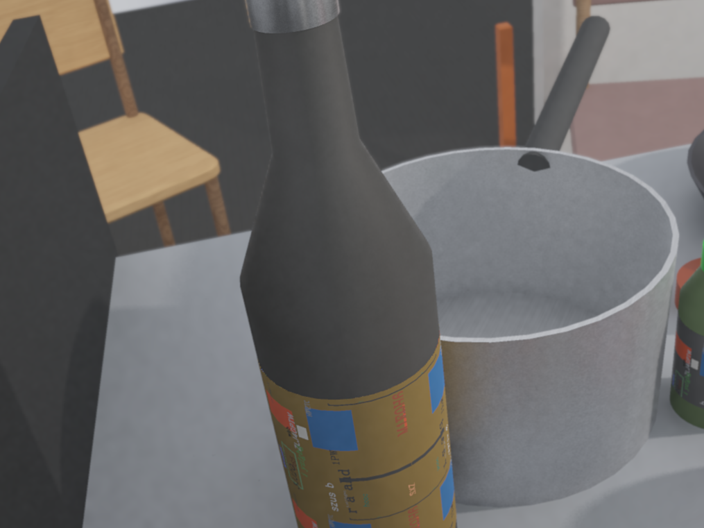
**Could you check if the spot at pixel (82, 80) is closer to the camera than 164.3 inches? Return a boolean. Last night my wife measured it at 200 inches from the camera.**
False

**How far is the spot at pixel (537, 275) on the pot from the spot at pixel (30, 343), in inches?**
18.2 inches

